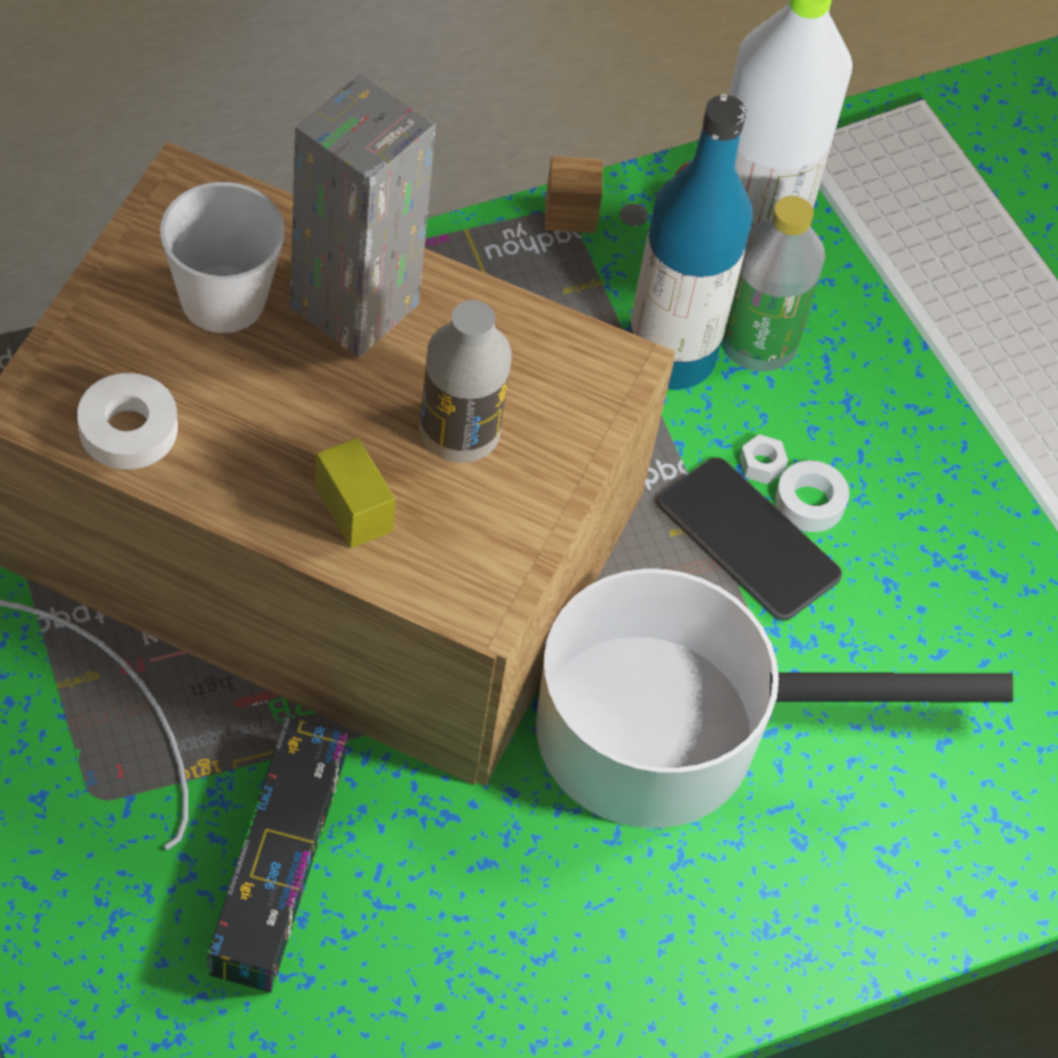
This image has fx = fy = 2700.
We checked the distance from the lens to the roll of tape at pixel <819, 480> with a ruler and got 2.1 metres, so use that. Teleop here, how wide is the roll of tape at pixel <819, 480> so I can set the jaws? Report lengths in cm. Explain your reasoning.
Depth = 210.0 cm, as given
Edge pixels: (780, 485), (844, 507)
Apparent size = √((844 - 780)² + (507 - 485)²) = 68 px
Real size = depth × apparent size / focal length = 210.0 × 68 / 2700 = 5.3 cm
